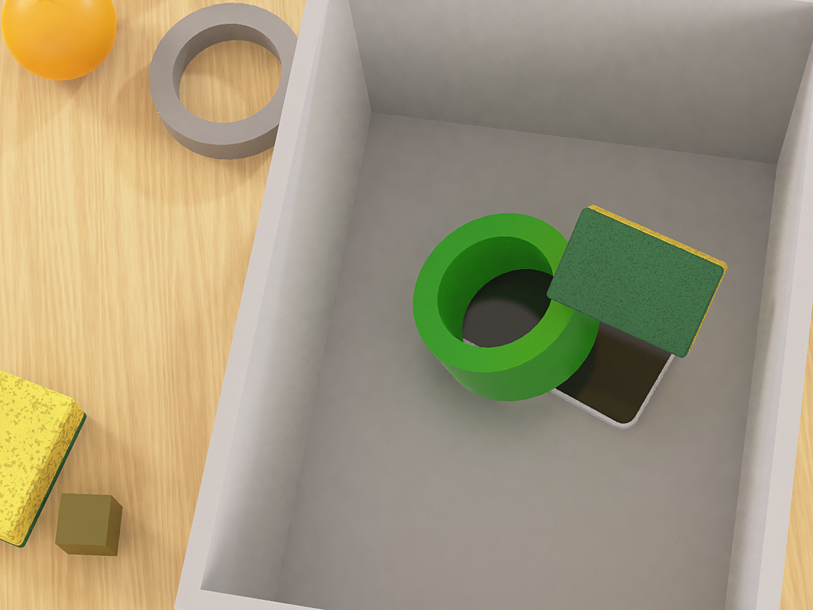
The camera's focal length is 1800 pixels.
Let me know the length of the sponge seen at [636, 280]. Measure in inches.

3.6

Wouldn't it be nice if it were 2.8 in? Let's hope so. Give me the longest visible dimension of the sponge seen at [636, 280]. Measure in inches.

3.6

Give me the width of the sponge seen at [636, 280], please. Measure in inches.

2.4

